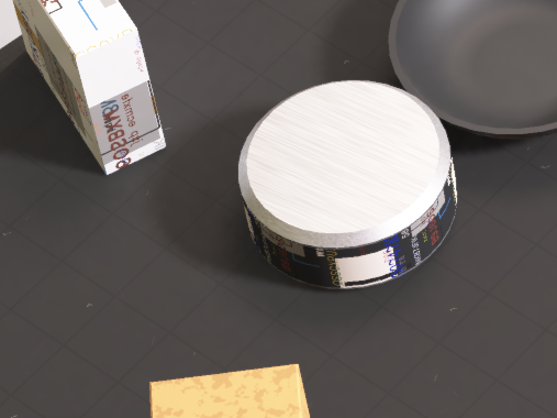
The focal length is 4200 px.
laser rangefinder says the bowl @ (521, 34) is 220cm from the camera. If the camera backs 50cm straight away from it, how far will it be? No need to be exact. 270cm
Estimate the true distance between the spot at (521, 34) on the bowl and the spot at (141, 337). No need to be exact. 26cm
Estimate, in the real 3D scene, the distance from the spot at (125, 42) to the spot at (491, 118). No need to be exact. 20cm
